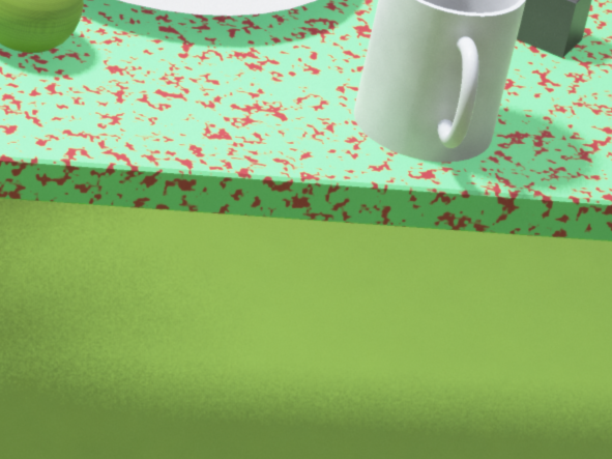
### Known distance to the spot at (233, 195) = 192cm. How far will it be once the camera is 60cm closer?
132cm

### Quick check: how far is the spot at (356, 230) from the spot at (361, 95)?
103cm

